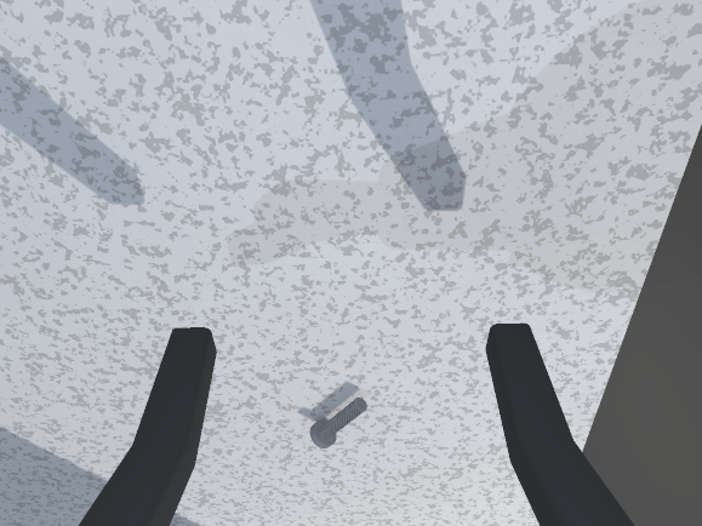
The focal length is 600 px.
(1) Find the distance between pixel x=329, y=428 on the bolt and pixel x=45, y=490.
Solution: 13.7 centimeters
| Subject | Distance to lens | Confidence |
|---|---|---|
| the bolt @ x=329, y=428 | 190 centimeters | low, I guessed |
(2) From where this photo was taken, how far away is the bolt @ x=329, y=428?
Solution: 20.8 centimeters
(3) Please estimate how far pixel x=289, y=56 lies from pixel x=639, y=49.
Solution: 7.2 centimeters
